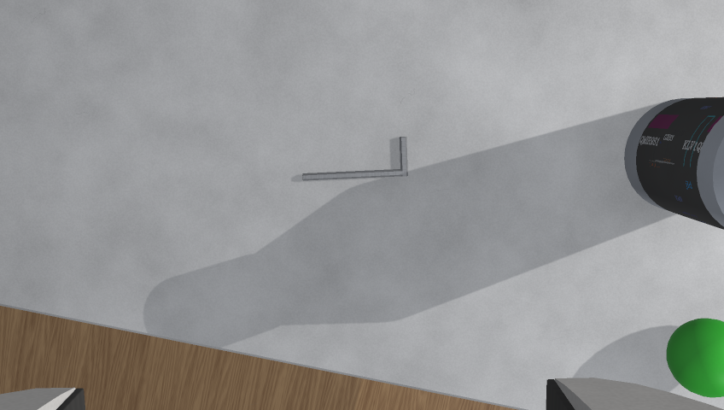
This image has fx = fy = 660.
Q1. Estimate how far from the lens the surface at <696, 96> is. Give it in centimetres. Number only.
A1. 34.2

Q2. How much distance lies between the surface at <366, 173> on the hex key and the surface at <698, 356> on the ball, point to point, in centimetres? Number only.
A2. 18.8

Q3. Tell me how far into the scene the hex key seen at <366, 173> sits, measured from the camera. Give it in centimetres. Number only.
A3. 34.3

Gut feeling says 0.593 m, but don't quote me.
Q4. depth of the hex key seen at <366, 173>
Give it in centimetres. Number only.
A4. 34.3

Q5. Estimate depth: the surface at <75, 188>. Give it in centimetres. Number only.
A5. 34.7

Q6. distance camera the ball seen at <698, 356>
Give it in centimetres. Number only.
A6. 32.7

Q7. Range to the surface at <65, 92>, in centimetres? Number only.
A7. 34

